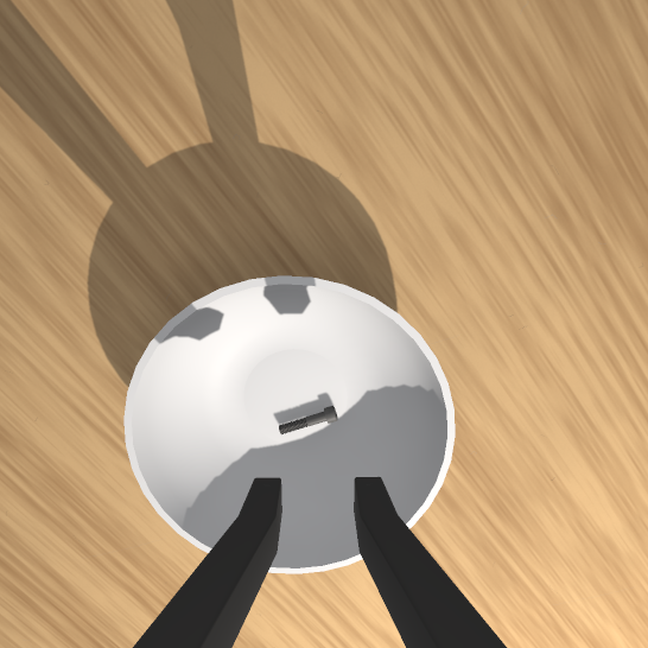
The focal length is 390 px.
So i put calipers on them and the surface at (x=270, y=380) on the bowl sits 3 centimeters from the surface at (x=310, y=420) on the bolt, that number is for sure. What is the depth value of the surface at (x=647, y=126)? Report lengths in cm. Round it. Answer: The depth is 18 centimeters.
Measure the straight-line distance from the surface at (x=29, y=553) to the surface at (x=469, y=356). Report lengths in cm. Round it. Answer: I get 29 centimeters.
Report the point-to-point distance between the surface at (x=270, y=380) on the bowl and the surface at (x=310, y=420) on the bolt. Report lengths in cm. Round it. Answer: Using the given value, 3 centimeters.
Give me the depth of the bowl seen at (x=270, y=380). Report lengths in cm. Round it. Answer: That's 21 centimeters.
